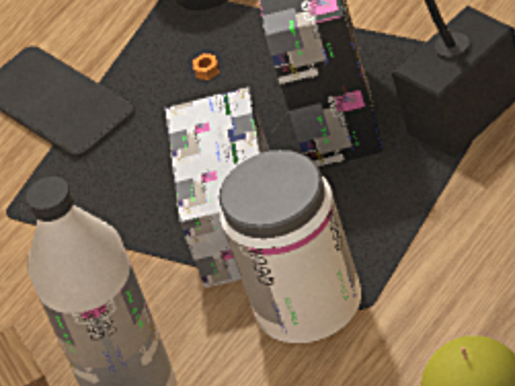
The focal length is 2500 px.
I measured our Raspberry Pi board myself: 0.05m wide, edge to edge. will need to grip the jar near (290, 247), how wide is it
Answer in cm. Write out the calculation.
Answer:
Distance ≈ 180.0 cm
Edge pixels: (235, 264), (341, 229)
Size in the image = √((341 − 235)² + (264 − 229)²) = 112 px
Real size = distance × size in the image ÷ focal length = 180.0 × 112 ÷ 2500 = 8.1 cm
